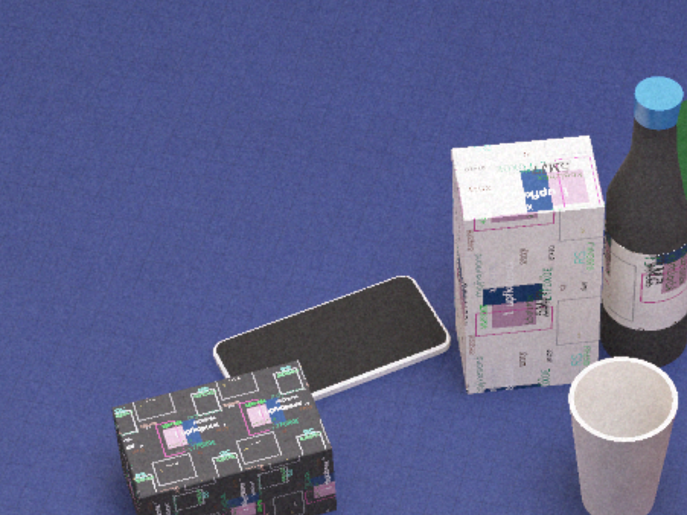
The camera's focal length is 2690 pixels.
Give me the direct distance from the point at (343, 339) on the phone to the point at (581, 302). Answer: 0.6 ft
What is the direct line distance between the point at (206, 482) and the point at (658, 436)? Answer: 0.9 ft
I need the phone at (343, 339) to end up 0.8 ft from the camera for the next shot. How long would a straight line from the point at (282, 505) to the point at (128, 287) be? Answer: 0.8 ft
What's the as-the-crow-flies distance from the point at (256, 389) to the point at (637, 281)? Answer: 0.8 ft
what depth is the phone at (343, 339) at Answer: 6 ft
